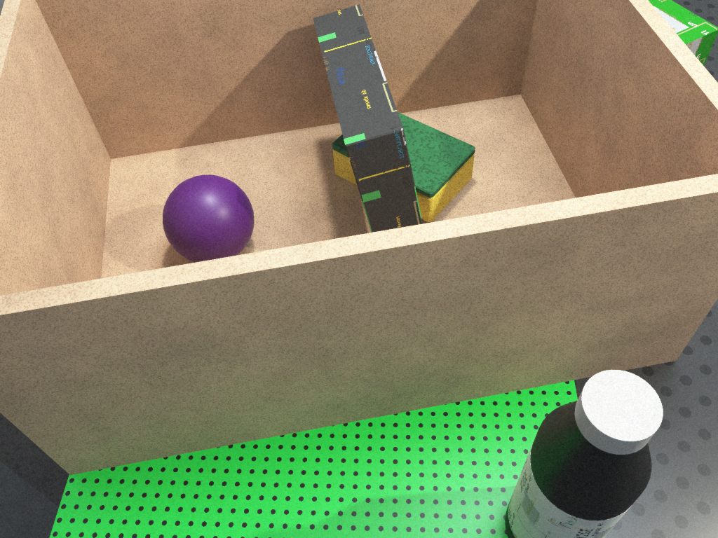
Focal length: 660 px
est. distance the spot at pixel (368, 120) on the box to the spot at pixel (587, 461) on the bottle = 24 cm.
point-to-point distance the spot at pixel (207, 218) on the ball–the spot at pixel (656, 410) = 31 cm.
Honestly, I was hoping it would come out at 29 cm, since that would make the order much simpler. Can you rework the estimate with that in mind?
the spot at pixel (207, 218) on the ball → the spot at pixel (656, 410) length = 31 cm.
